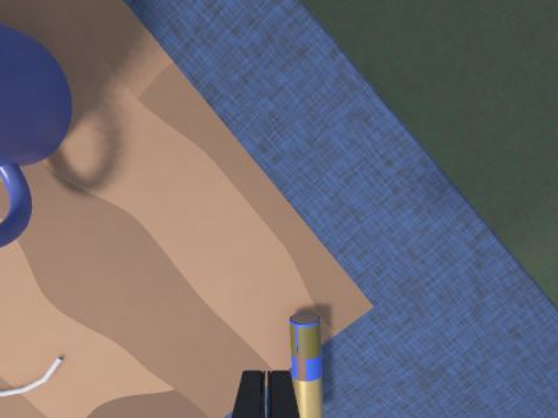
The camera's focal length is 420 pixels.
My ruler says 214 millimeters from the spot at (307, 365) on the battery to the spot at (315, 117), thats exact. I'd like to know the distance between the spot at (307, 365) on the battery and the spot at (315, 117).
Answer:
I'll go with the given 214 millimeters.
